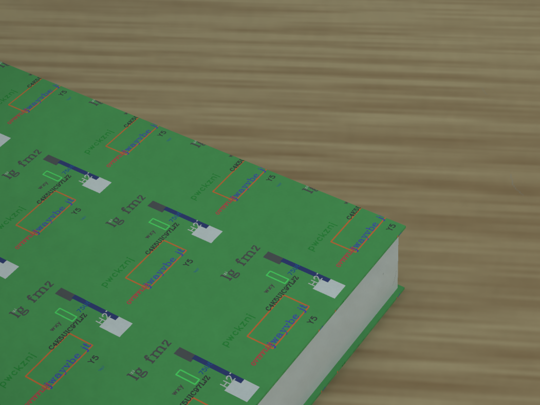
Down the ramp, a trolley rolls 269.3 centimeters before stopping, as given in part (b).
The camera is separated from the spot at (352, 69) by 56.1 centimeters.
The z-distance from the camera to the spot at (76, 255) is 43.9 centimeters.
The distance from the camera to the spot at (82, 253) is 44 centimeters.
